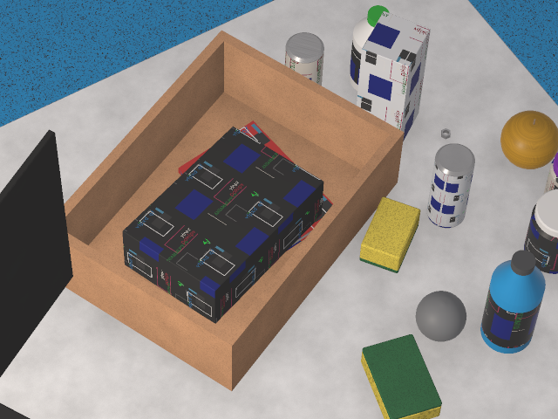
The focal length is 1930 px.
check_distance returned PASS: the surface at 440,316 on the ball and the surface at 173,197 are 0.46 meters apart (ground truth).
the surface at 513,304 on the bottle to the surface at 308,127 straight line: 0.52 meters.
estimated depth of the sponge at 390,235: 3.11 meters.
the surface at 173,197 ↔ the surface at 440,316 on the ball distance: 0.46 meters.
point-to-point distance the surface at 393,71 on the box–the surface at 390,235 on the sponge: 0.26 meters.
